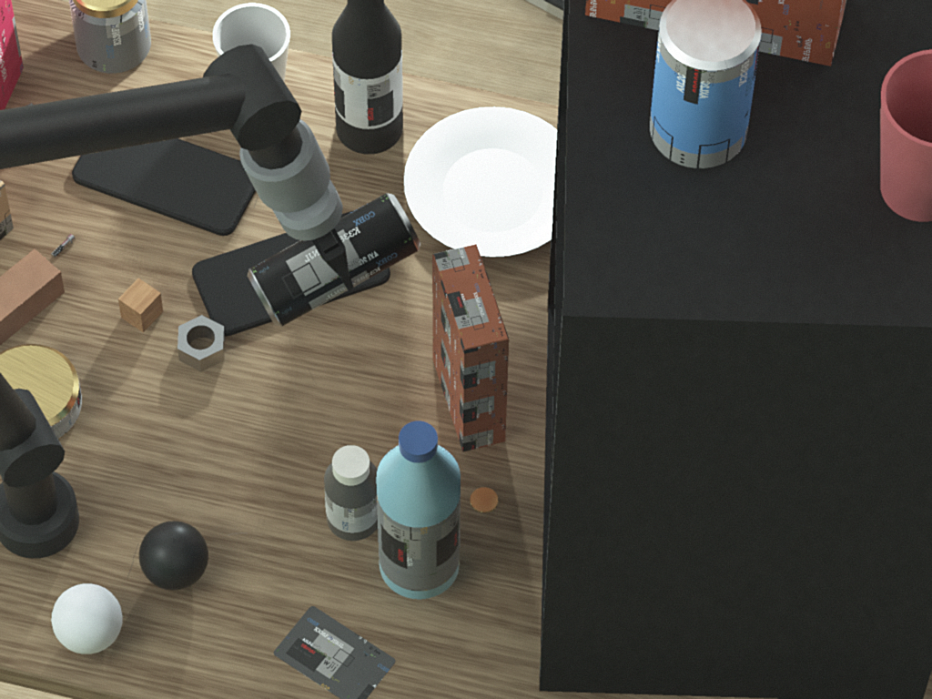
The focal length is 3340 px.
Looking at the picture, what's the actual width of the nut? approximately 0.04 m
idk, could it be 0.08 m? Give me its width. approximately 0.04 m
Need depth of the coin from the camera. approximately 2.78 m
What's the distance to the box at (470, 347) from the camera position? approximately 2.66 m
